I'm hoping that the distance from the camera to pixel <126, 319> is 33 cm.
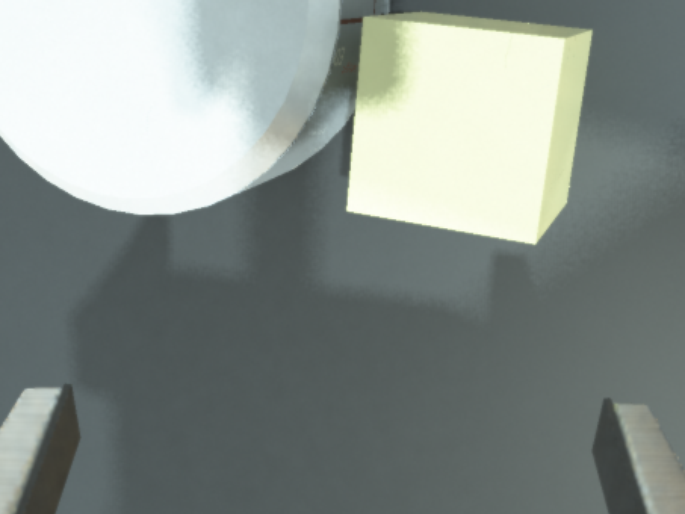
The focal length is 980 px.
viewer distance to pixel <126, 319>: 23.7 cm
